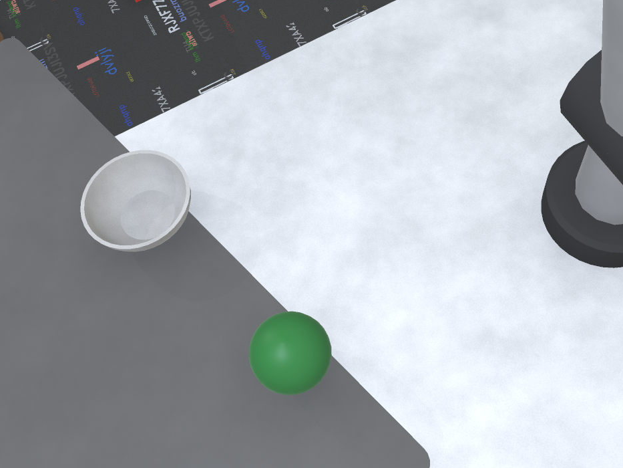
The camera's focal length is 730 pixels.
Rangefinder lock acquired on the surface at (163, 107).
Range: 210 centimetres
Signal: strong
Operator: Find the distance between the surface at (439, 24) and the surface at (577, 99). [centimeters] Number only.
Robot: 27.7
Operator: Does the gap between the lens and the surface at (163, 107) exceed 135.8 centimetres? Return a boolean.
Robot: True
